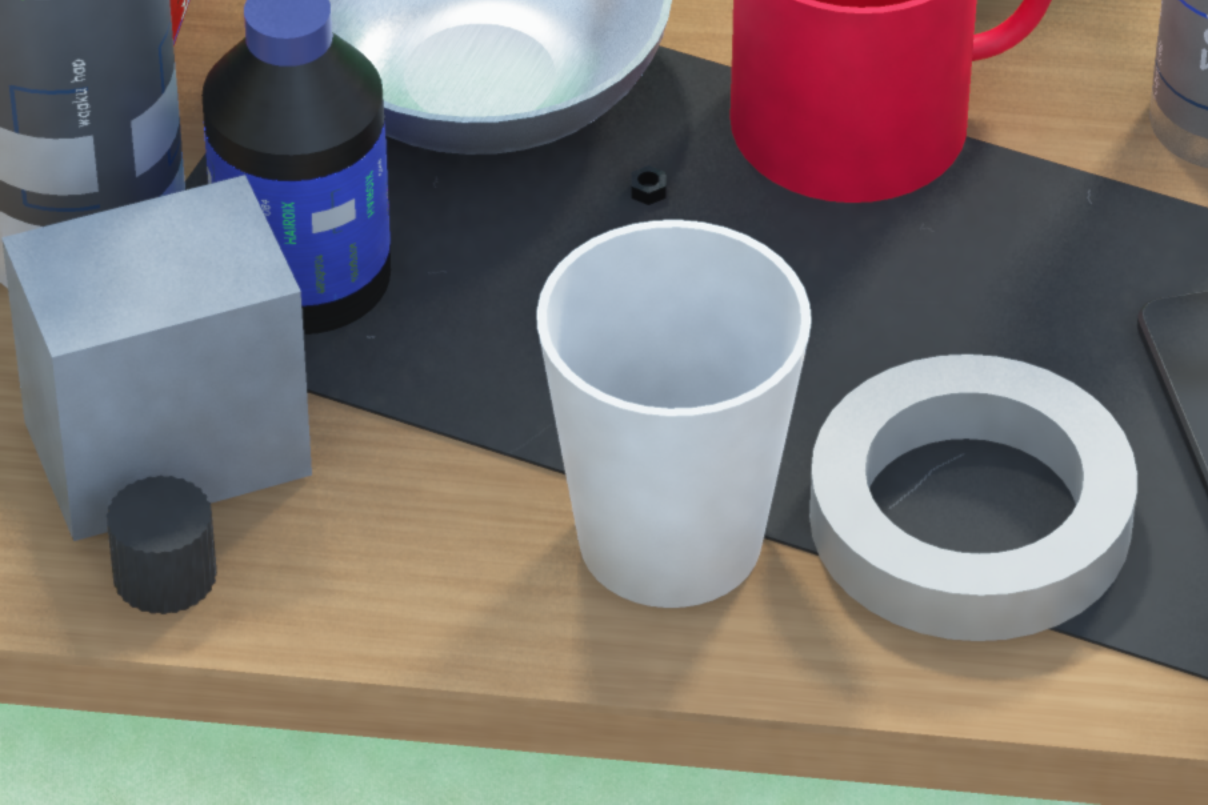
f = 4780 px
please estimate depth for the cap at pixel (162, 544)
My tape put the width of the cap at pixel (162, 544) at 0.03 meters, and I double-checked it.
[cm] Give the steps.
Actual span ≈ 3.0 cm (as stated)
Endpoints: (109, 550), (213, 539)
Apparent span = √((213 − 109)² + (550 − 539)²) = 105 px
Depth = focal length × actual span / apparent span = 4780 × 3.0 / 105 = 136.6 cm
